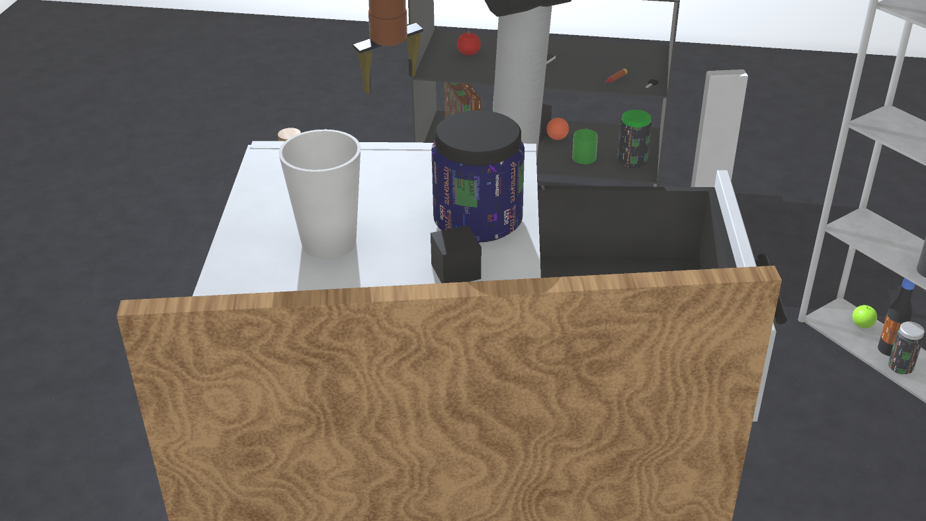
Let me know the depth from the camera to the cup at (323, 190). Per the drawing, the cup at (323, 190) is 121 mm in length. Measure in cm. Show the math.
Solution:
True size ≈ 12.1 cm (your figure)
Edge pixels: (319, 129), (319, 258)
Apparent size = 258 − 129 = 129 px
Focal length ≈ 1100 px
Depth = focal length × true size ÷ apparent size = 1100 × 12.1 ÷ 129 = 103.2 cm
